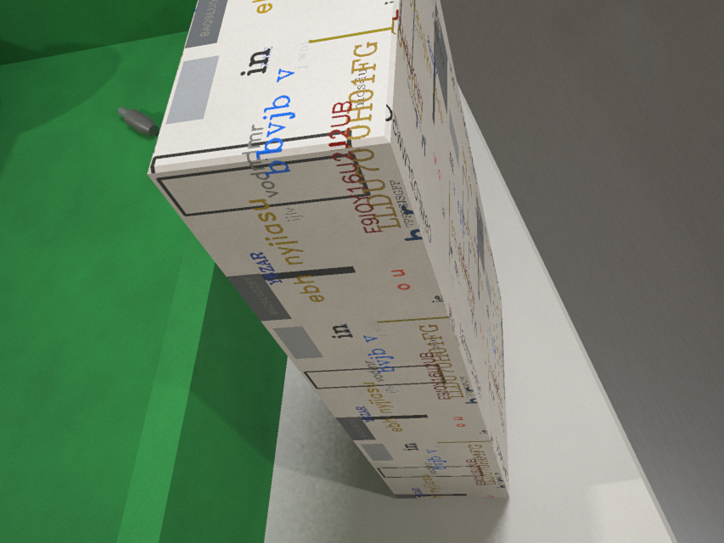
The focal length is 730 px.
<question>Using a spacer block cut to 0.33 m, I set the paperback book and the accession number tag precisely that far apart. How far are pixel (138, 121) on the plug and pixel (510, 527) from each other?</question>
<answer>Approx. 0.293 m</answer>
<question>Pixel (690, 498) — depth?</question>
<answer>Approx. 1.076 m</answer>
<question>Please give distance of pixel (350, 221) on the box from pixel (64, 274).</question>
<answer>Approx. 0.29 m</answer>
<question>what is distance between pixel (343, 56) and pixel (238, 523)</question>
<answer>Approx. 0.187 m</answer>
